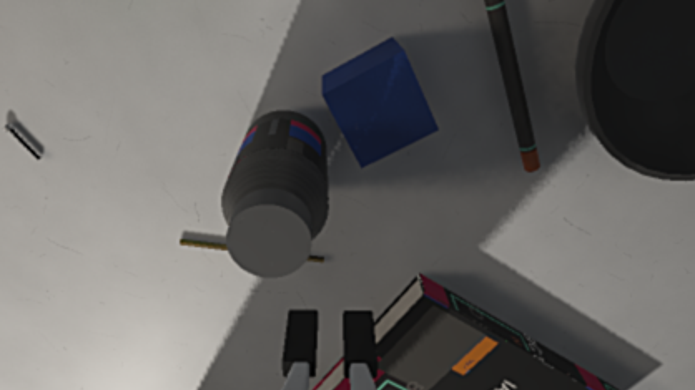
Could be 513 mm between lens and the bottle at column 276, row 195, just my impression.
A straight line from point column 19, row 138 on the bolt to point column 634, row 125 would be 298 mm long.
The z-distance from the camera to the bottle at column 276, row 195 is 171 mm.
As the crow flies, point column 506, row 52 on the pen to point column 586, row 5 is 40 mm.
